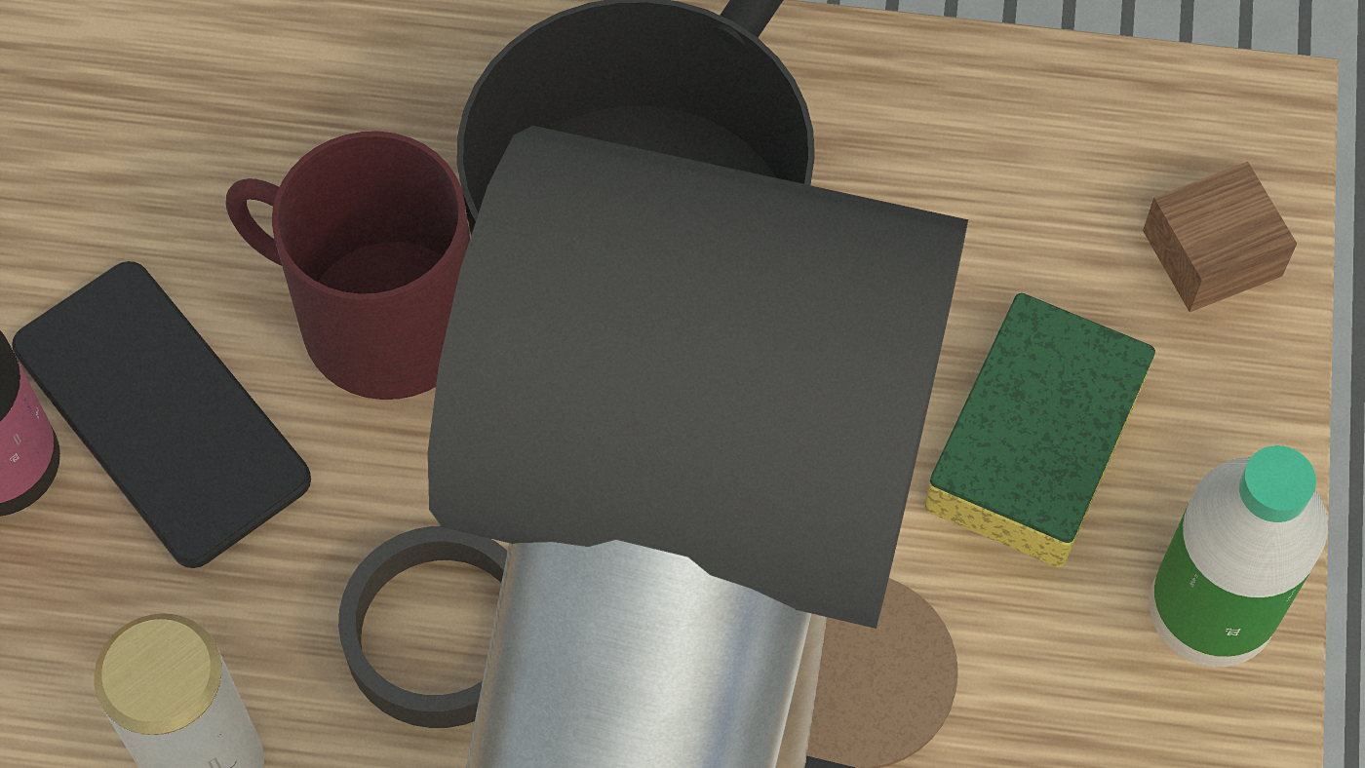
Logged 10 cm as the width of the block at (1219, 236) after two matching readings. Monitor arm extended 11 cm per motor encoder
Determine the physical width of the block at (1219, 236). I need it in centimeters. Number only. 10
